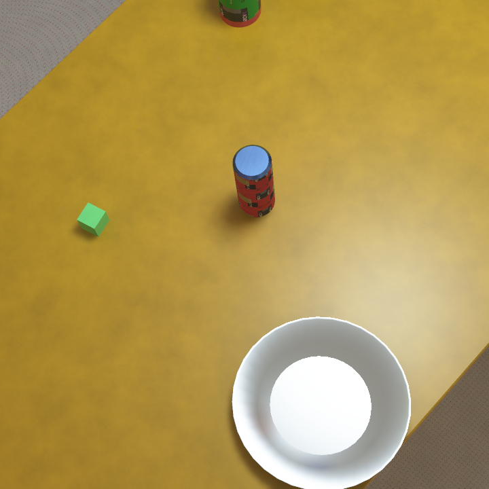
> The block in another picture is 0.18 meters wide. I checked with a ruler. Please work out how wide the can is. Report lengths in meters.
~0.05 meters
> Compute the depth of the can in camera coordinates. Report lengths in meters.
~1.35 meters
